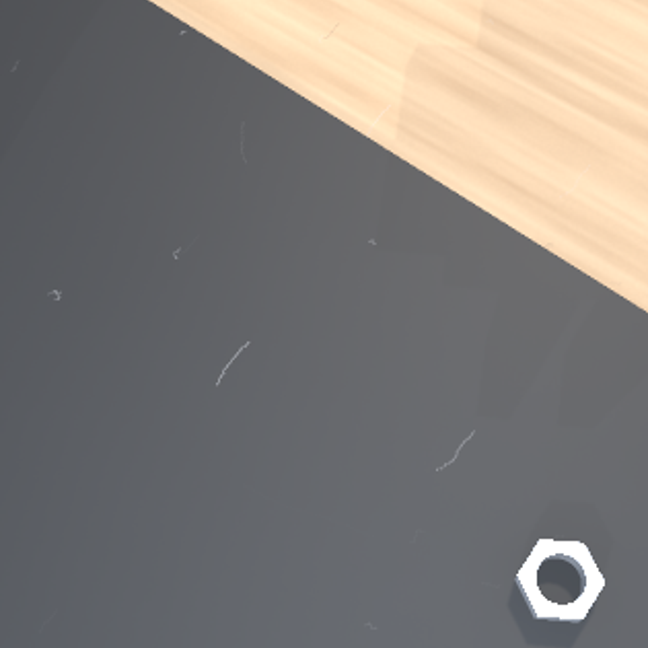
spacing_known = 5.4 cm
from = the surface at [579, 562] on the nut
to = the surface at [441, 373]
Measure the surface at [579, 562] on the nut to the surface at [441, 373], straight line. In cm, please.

5.4 centimeters

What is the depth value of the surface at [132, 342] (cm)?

approx. 26.6 centimeters

